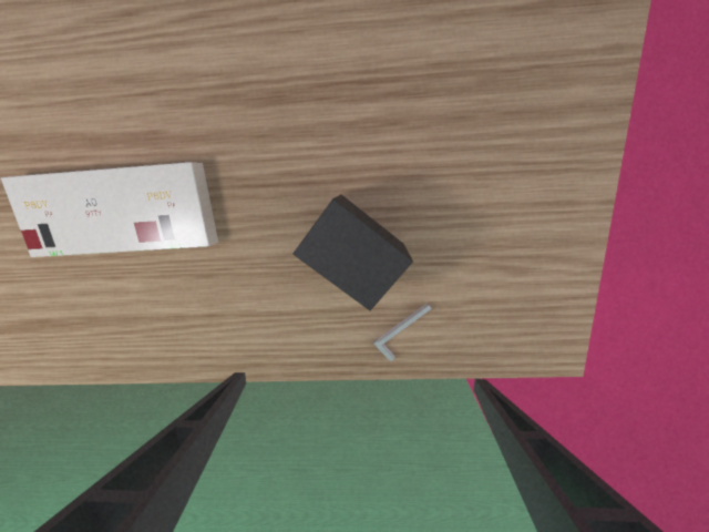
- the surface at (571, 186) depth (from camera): 0.299m.
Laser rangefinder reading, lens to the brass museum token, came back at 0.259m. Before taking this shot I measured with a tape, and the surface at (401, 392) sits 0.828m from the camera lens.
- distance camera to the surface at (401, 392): 0.828m.
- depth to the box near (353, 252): 0.251m.
